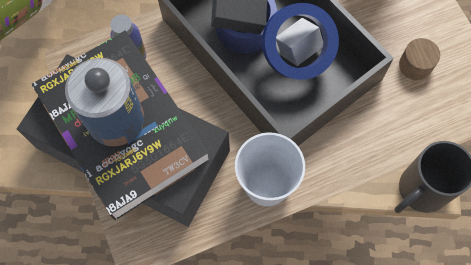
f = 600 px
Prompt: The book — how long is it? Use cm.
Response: 21.5

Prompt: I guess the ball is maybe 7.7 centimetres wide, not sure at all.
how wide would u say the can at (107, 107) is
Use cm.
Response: 7.1

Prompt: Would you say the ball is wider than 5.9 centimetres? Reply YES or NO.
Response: NO

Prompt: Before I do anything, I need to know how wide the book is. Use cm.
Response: 14.5

